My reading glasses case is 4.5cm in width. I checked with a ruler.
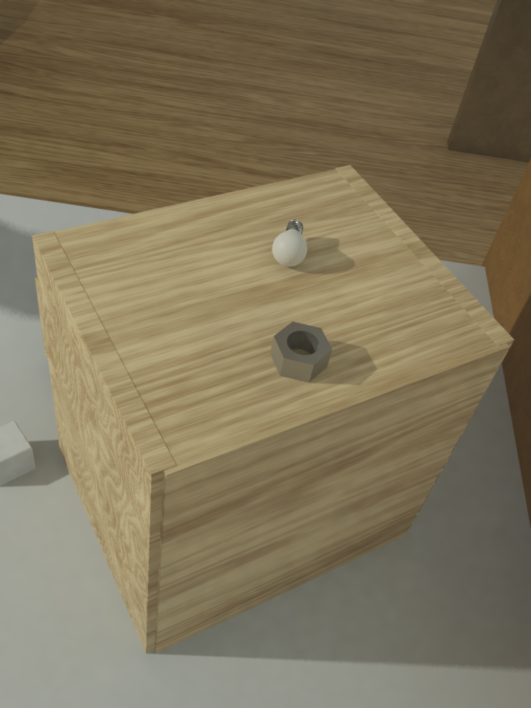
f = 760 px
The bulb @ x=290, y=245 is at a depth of 52cm.
